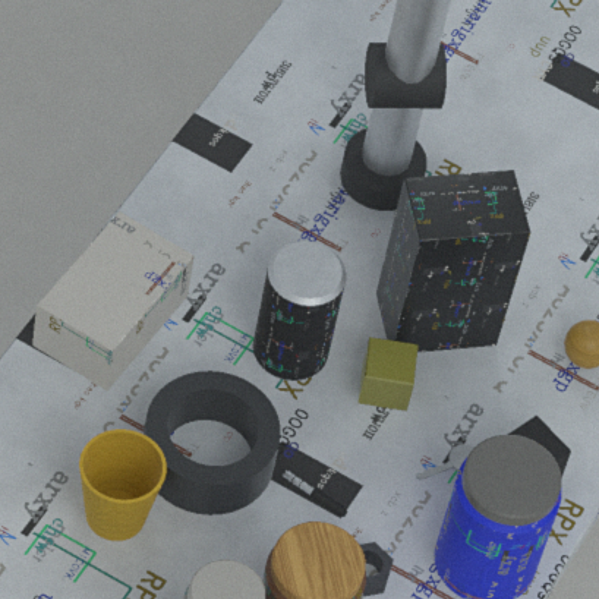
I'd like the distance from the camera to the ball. 2.89 m
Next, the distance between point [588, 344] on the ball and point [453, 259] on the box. 0.17 m
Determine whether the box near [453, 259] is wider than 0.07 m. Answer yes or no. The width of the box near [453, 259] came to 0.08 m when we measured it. yes
